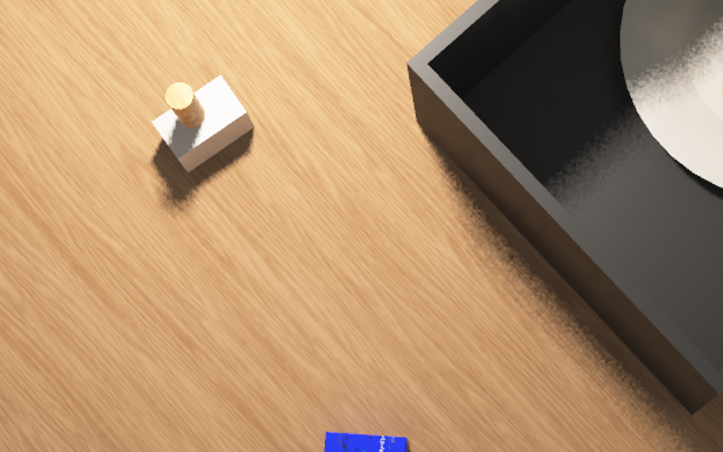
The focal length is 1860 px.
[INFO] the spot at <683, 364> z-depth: 4 ft
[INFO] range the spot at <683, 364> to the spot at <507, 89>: 0.9 ft
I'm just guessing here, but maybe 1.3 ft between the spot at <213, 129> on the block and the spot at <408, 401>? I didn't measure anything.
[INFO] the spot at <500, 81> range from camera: 4.6 ft
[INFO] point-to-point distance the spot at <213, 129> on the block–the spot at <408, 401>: 0.8 ft
